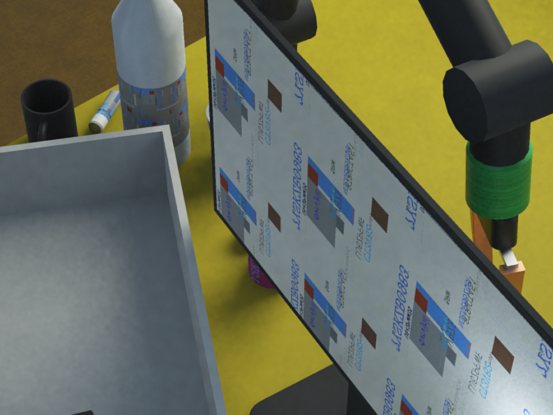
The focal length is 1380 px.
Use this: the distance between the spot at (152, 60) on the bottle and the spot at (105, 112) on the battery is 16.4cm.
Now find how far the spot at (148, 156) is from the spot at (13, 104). 100.3cm
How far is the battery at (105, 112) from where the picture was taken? 140.9cm
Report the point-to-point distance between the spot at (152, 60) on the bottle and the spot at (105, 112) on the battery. 16.4cm
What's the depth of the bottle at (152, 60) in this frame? 126.2cm
